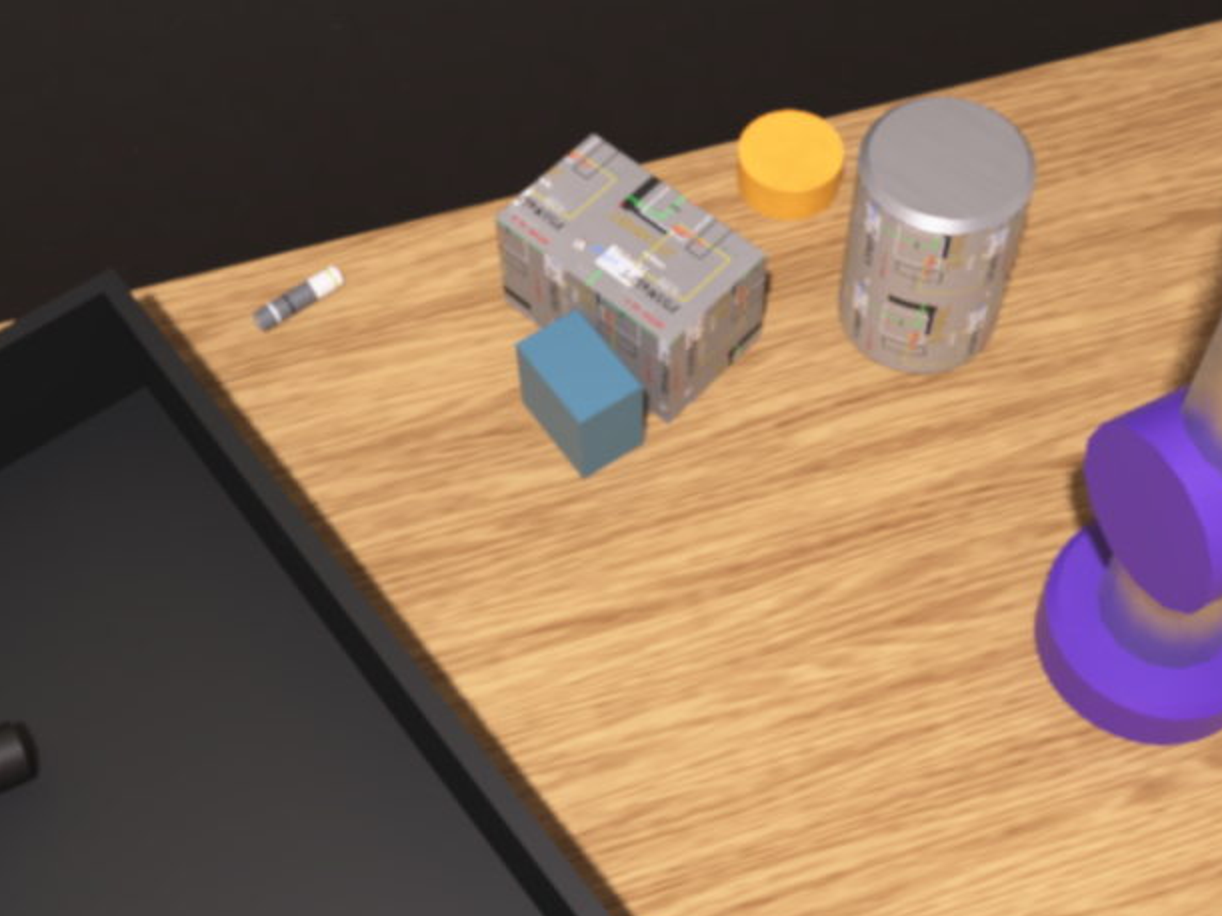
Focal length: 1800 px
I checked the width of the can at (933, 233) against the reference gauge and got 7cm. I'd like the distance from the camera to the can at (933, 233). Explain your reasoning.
Physical size ≈ 7.0 cm (as stated)
Edges: (849, 221), (1015, 249)
Size in pixels = √((1015 - 849)² + (249 - 221)²) = 168 px
Depth = focal length × physical size / size in pixels = 1800 × 7.0 / 168 = 75.0 cm
